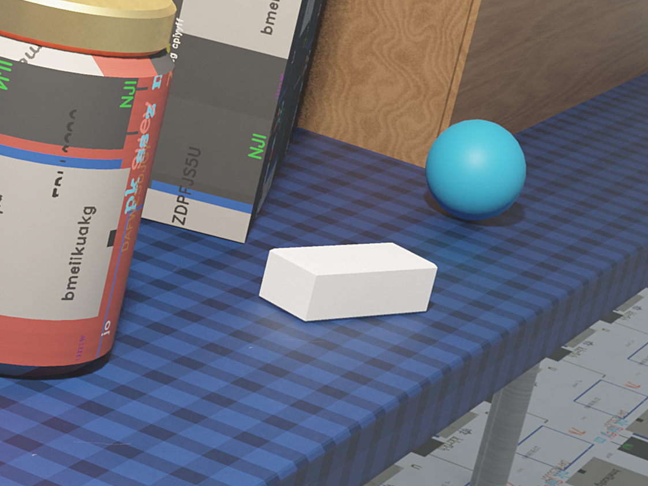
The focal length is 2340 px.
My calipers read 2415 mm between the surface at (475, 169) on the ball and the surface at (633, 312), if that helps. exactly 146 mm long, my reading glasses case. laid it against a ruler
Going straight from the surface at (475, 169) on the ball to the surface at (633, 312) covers 2415 mm.
